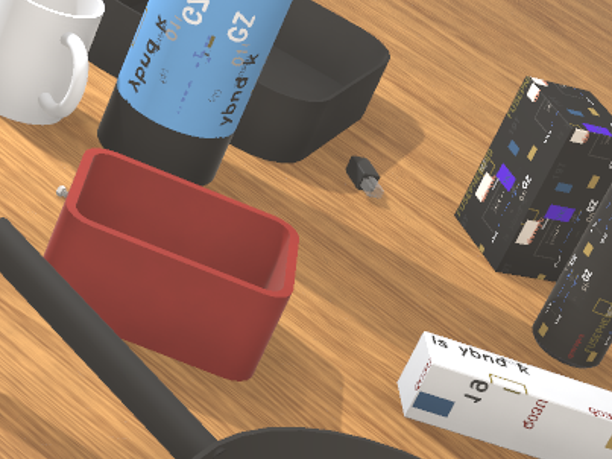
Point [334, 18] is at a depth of 151.7 cm.
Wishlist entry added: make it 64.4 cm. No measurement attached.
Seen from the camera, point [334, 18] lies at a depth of 151.7 cm.
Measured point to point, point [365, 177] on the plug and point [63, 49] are 26.3 cm apart.
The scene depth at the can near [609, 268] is 122.6 cm.
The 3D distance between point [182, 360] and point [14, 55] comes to 27.5 cm.
